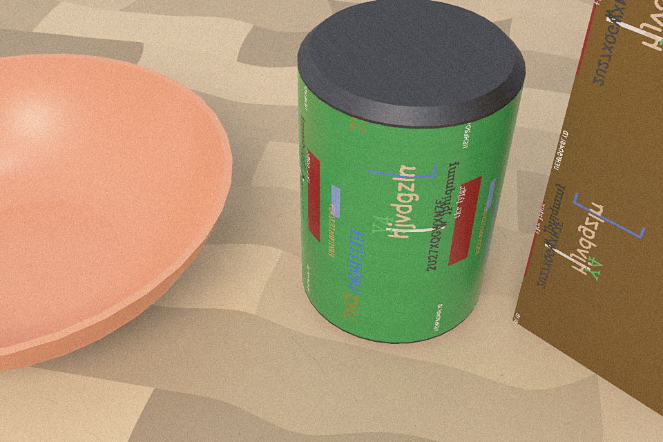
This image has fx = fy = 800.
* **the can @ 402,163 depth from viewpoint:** 24.3 cm
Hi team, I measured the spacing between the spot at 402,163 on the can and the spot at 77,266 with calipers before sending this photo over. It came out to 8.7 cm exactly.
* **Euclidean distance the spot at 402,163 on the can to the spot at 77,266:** 8.7 cm
